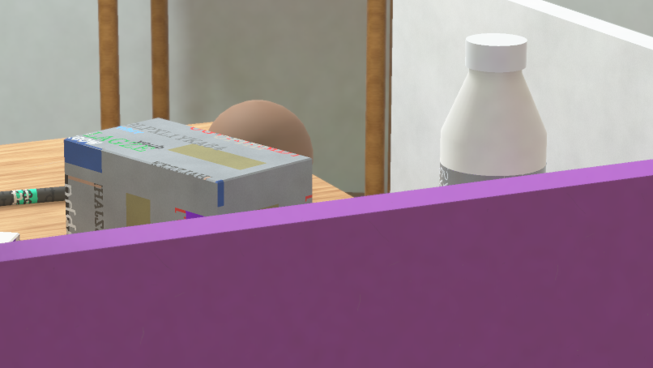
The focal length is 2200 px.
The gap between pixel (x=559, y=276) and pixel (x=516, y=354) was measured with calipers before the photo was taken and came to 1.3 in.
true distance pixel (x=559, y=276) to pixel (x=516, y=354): 1.3 in
